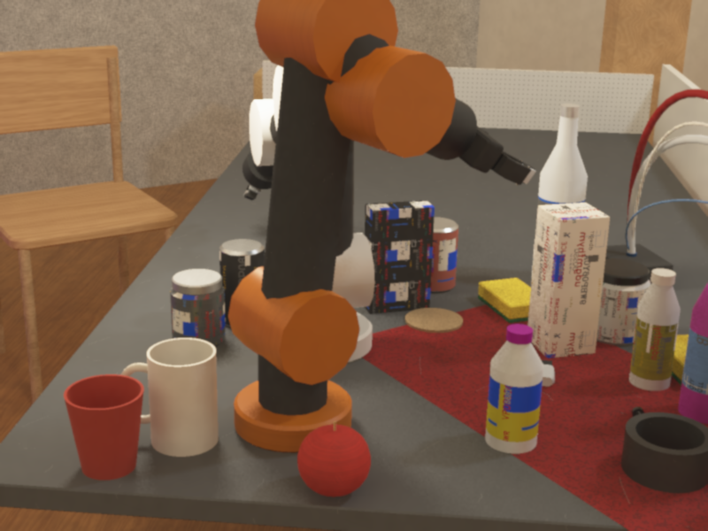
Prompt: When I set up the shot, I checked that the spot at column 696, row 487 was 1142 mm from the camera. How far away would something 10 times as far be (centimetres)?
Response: 1142 centimetres.

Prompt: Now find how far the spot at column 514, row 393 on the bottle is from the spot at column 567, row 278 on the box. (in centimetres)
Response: 29.4 centimetres.

